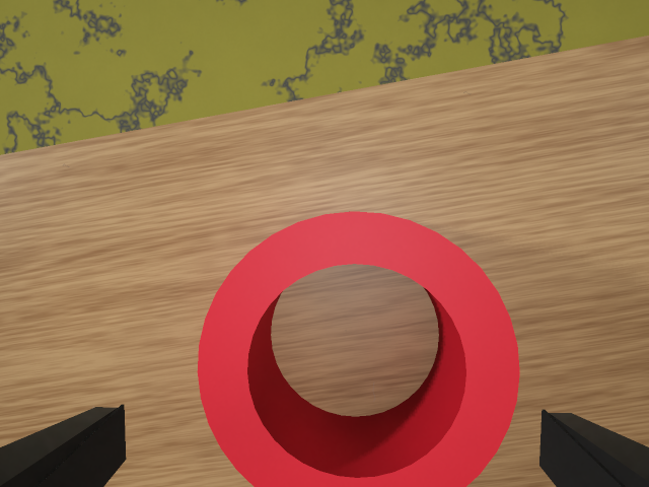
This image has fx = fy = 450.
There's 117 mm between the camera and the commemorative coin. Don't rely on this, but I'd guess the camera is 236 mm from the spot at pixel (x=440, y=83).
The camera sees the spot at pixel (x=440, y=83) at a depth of 195 mm.
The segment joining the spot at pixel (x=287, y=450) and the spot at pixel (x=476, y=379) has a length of 71 mm.
